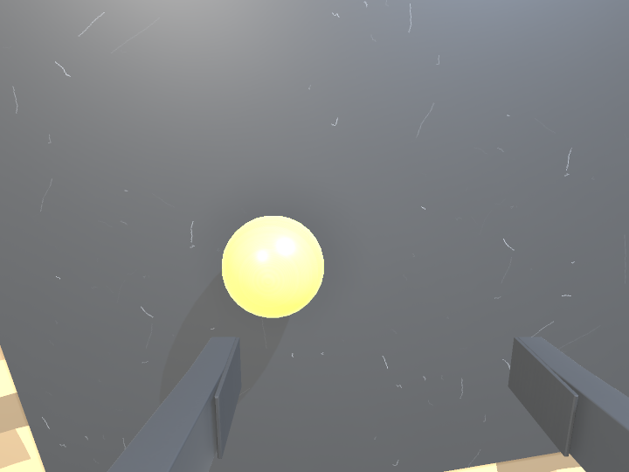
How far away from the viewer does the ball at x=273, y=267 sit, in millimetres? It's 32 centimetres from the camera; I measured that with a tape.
320 mm
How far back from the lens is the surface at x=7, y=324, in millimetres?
420 mm
